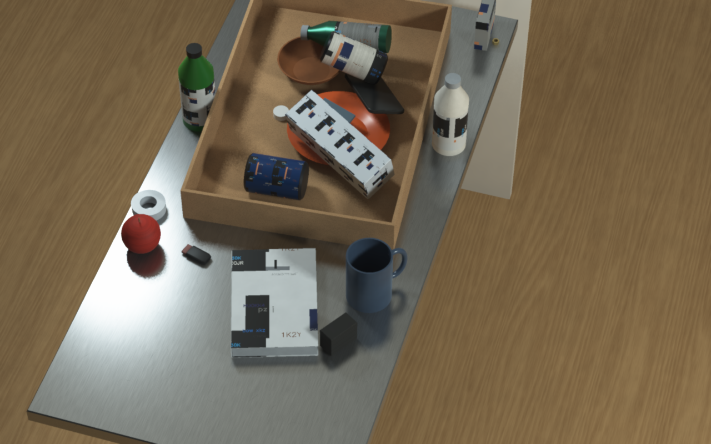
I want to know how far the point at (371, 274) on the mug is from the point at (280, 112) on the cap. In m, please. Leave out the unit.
0.52
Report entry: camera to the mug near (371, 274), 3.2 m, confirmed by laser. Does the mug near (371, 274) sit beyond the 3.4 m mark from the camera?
No.
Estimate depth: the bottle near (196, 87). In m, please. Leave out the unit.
3.48
